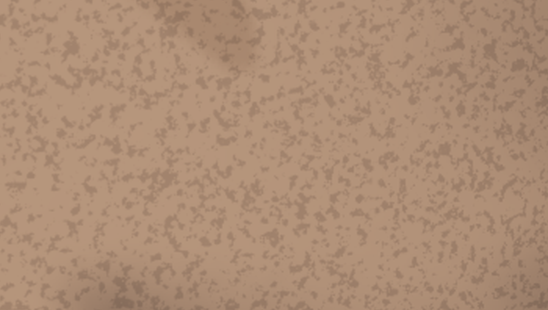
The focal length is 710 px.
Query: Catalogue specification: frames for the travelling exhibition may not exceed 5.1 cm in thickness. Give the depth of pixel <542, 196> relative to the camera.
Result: Around 18.4 cm.
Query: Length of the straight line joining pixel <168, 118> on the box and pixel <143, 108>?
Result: 0.6 cm or so.
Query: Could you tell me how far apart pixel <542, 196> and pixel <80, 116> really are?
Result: Looks like 11.5 cm.
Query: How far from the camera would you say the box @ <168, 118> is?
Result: Roughly 15.3 cm from the viewpoint.
